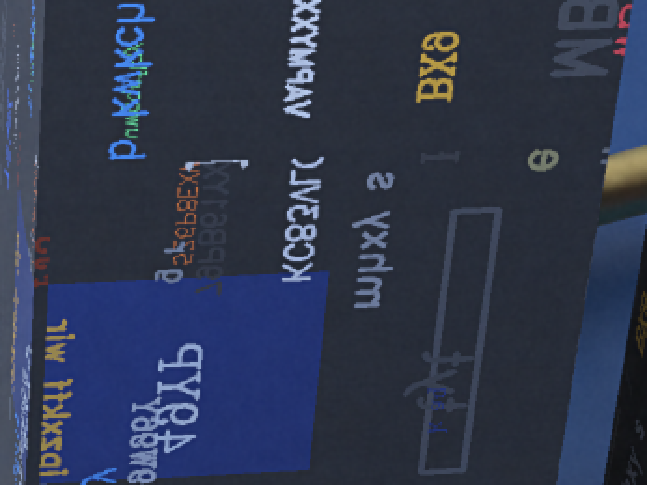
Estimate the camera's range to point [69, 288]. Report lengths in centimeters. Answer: 46.9 cm.
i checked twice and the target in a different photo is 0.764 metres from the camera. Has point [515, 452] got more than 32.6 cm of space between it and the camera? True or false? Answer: True.
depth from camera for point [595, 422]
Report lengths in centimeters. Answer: 69.8 cm.
